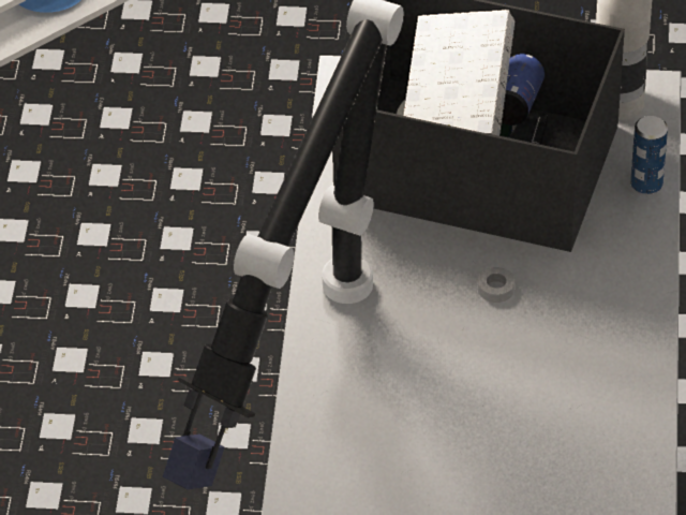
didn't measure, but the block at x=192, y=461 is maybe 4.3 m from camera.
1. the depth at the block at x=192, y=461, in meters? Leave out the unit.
4.38
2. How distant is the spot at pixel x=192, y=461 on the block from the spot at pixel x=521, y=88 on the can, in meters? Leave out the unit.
0.91
